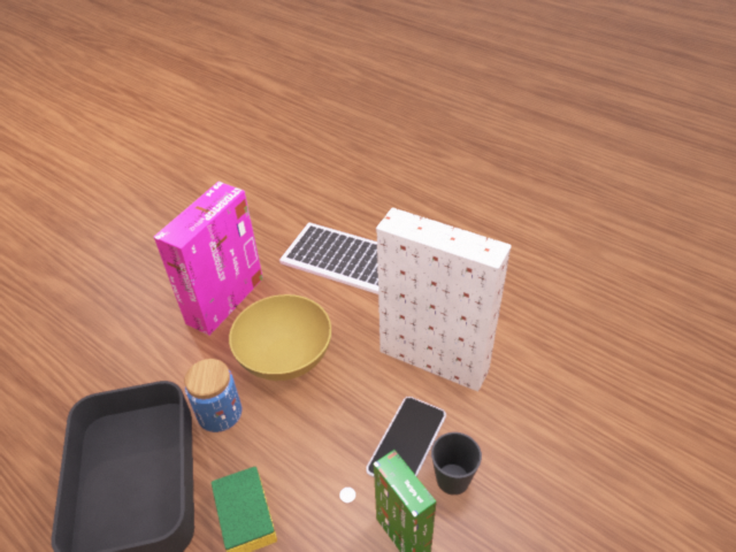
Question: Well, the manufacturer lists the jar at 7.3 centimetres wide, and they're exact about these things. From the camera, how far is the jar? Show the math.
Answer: Actual size ≈ 7.3 cm (from the question)
Endpoints: (190, 402), (235, 388)
Size in pixels = √((235 - 190)² + (402 - 388)²) = 47 px
Focal length ≈ 640 px
Depth = focal length · actual size / size in pixels = 640 · 7.3 / 47 = 99.4 cm
